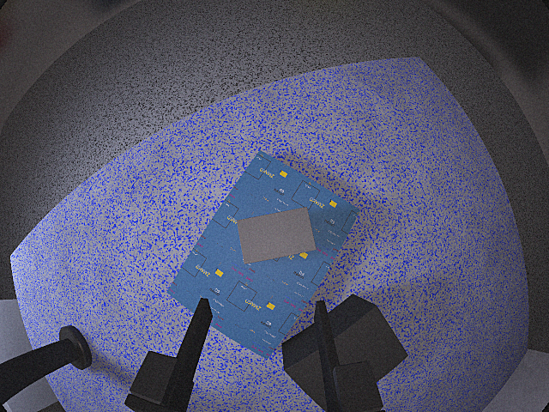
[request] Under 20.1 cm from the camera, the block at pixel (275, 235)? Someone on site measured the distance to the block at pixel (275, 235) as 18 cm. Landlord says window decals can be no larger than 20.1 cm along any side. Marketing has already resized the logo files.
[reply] Yes
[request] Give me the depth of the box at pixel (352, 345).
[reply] Depth: 14.6 cm.
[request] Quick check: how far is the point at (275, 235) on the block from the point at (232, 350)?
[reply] It comes to 15 cm.
